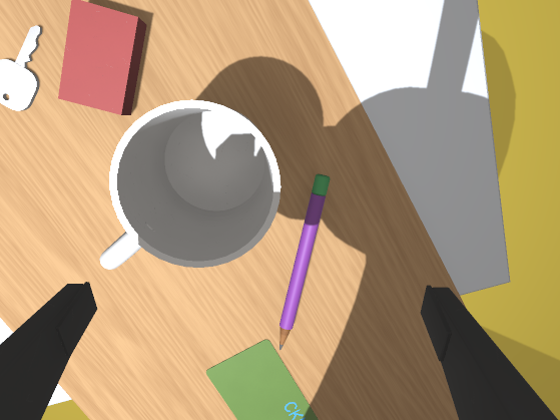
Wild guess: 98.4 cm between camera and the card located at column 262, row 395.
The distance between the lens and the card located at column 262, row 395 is 31.3 cm.
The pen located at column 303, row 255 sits 28 cm from the camera.
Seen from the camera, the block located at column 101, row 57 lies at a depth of 23.5 cm.
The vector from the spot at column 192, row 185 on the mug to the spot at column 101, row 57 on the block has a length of 9 cm.
